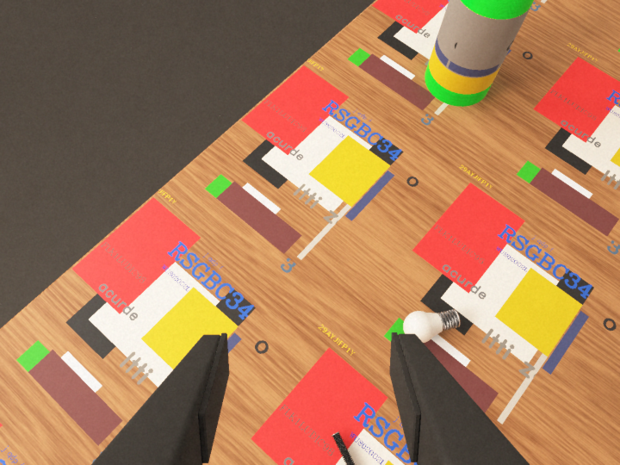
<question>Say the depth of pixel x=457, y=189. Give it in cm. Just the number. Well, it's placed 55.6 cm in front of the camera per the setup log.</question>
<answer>55.6</answer>
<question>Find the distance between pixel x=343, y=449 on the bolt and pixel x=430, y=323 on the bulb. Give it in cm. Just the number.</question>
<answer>12.4</answer>
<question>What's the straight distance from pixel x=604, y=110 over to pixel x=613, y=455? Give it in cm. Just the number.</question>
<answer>35.2</answer>
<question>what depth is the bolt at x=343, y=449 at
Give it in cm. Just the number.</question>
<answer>44</answer>
